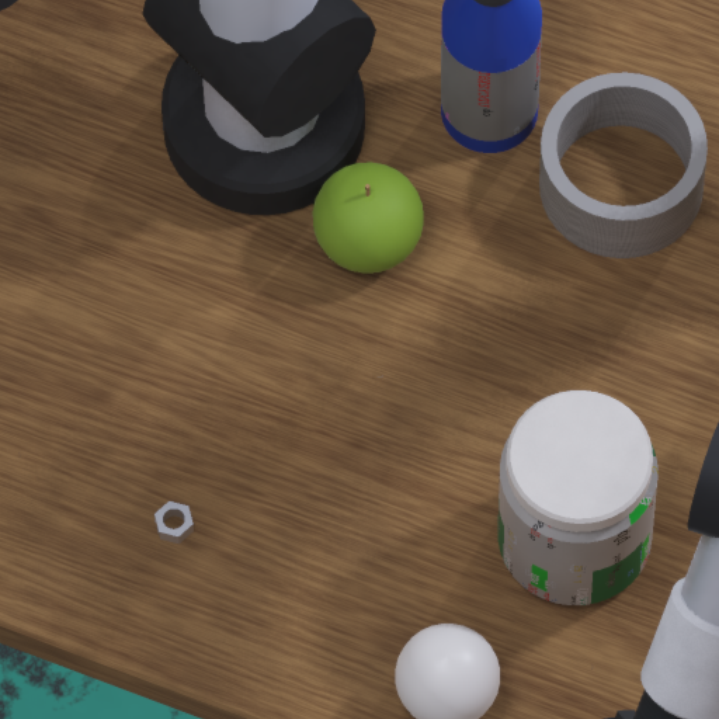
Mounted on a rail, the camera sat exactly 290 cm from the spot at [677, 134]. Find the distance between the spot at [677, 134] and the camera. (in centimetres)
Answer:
290 cm
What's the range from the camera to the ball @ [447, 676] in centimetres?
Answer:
274 cm
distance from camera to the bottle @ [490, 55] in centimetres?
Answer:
283 cm
